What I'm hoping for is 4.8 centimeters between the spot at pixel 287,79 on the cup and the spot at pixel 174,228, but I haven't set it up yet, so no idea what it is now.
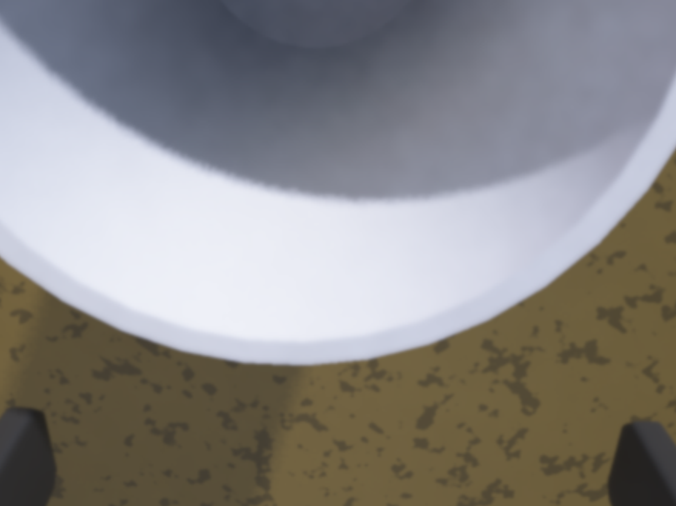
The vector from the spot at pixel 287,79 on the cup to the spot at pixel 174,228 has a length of 5.4 centimeters.
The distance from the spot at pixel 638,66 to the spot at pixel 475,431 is 14.6 centimeters.
